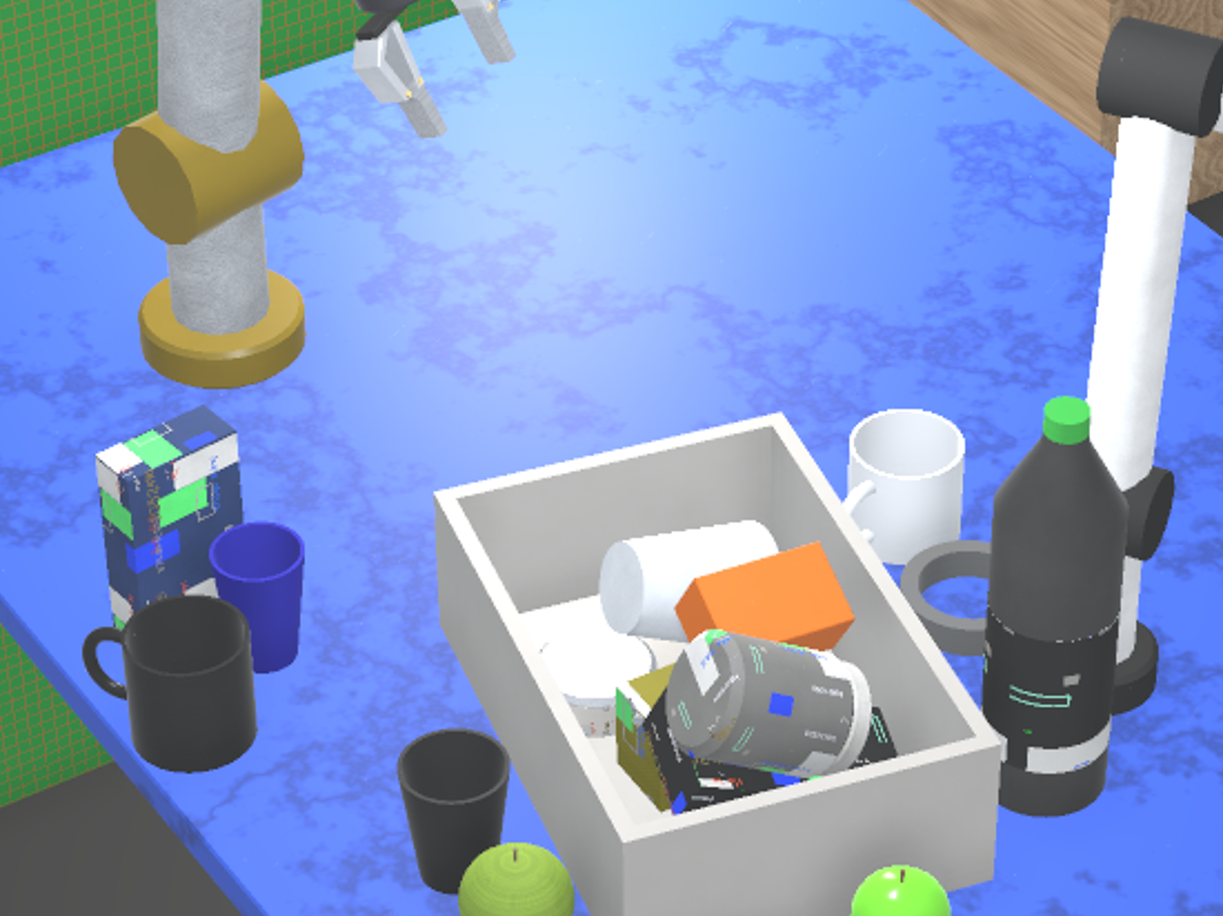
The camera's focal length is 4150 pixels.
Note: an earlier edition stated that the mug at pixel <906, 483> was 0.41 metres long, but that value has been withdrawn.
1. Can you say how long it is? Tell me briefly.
0.11 metres end to end.
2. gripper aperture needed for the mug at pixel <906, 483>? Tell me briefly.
Around 0.08 metres, I'd say.
